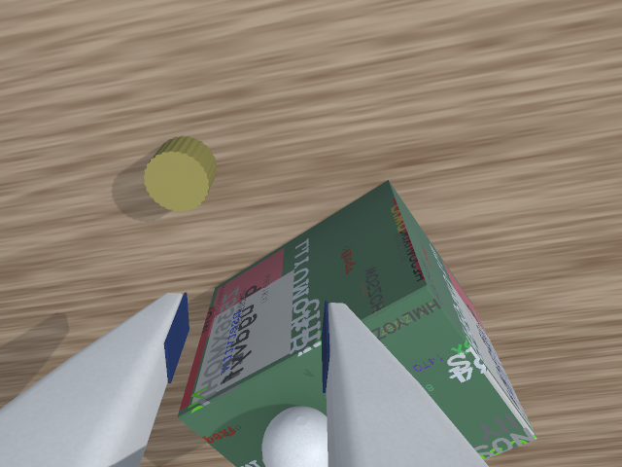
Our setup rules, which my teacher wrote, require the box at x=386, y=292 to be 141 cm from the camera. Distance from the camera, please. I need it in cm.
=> 18
